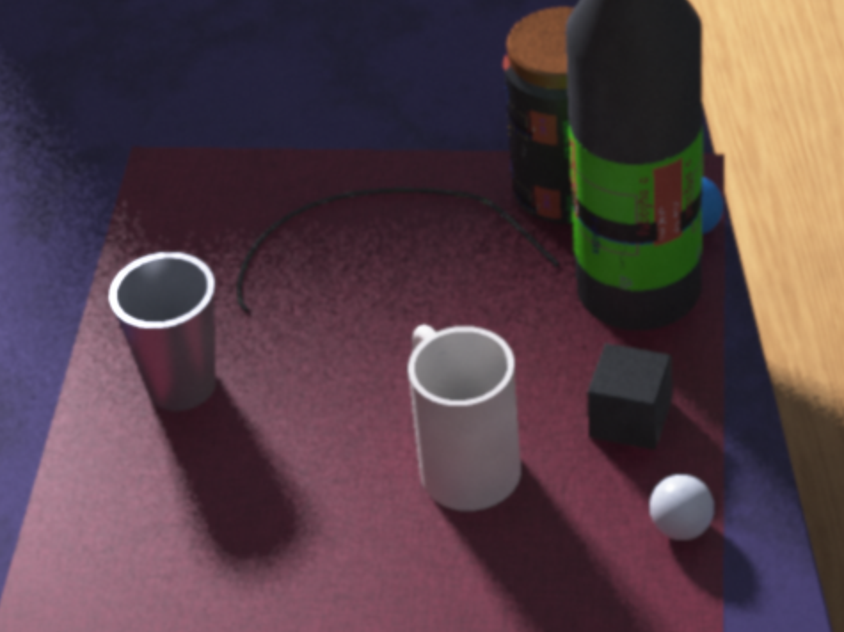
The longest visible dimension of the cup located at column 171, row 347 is 0.1 meters.
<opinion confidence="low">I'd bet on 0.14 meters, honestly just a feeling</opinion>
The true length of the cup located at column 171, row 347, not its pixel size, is 0.1 meters.
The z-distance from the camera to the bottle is 1.5 meters.
